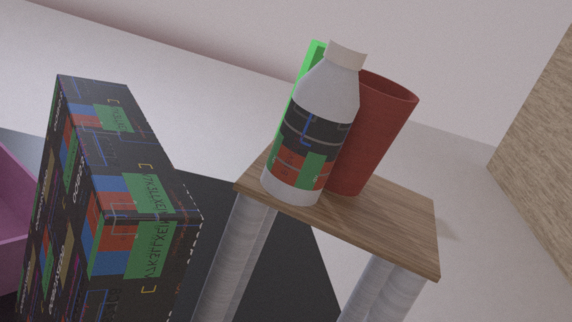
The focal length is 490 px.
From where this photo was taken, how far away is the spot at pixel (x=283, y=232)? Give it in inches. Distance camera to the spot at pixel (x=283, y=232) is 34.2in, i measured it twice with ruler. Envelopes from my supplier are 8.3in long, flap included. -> 34.2in
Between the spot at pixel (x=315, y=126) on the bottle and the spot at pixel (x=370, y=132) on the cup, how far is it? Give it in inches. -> About 2.5in
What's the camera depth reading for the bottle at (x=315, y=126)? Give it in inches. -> About 14.1in
